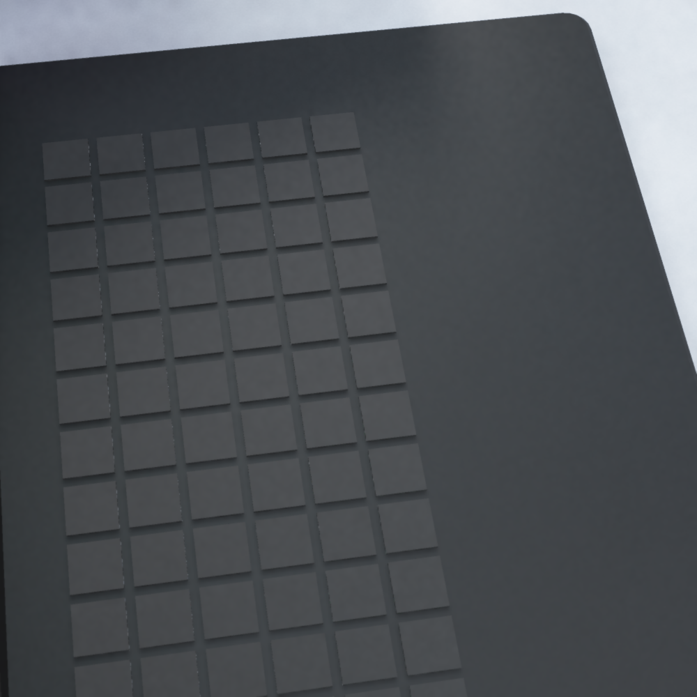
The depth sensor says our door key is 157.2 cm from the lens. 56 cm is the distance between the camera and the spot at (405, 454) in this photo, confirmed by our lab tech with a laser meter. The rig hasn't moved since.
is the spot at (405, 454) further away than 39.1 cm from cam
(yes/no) yes
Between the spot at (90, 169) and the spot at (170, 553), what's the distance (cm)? around 18.1 cm
